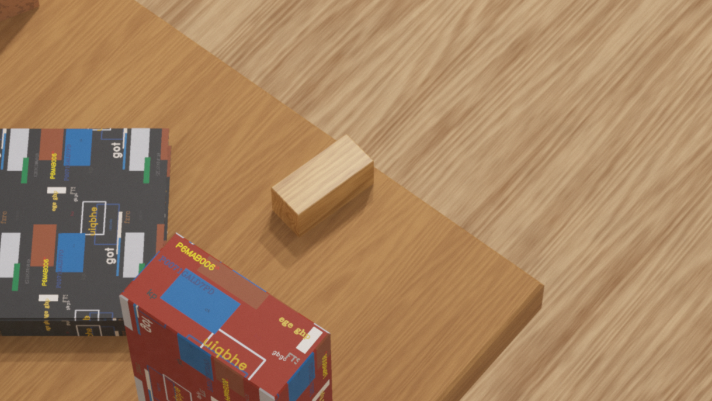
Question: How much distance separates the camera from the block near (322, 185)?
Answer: 1.29 m from the camera.

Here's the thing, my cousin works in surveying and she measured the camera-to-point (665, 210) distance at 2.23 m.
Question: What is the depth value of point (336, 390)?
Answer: The depth is 1.25 m.

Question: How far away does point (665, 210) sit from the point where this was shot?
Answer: According to the information above, 2.23 m.

